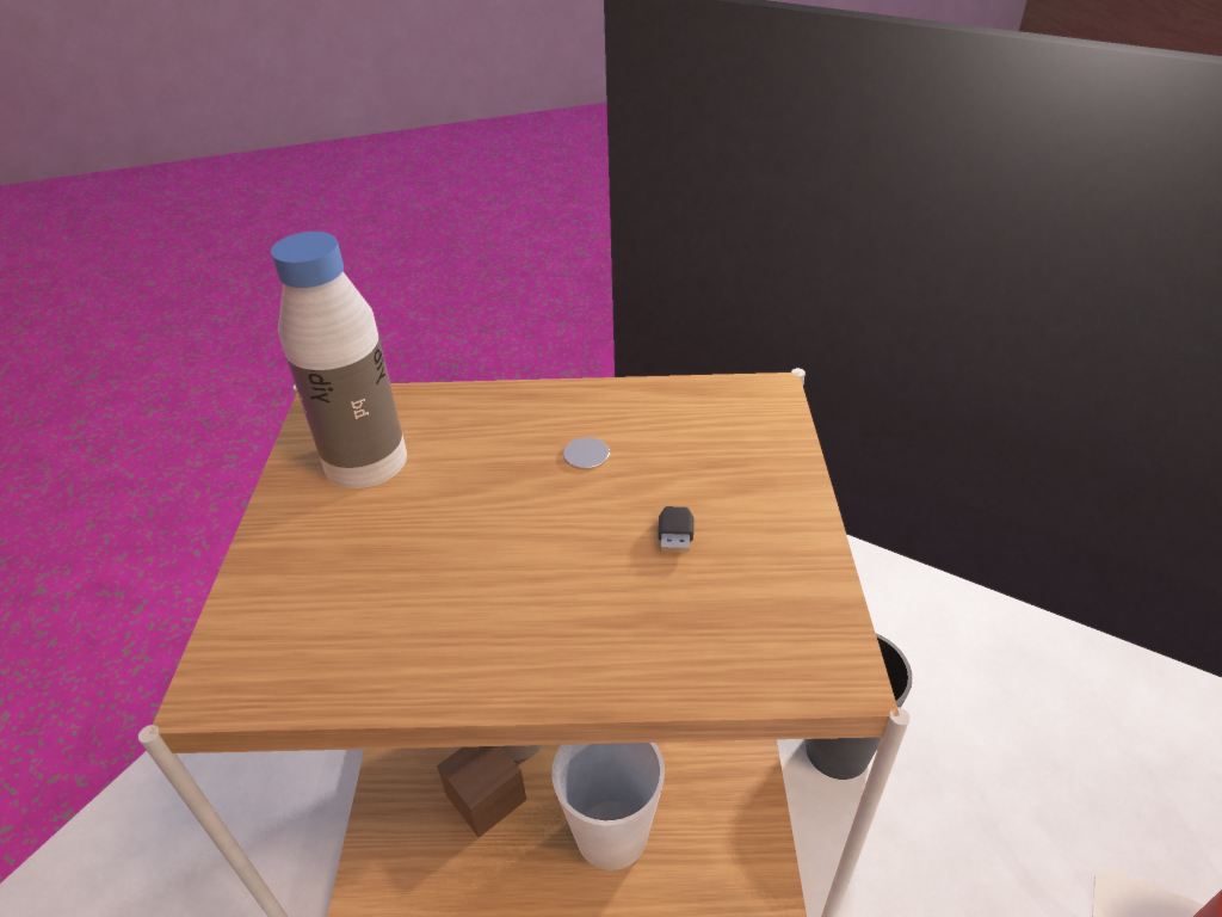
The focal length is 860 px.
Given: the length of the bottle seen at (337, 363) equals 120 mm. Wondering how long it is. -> 120 mm
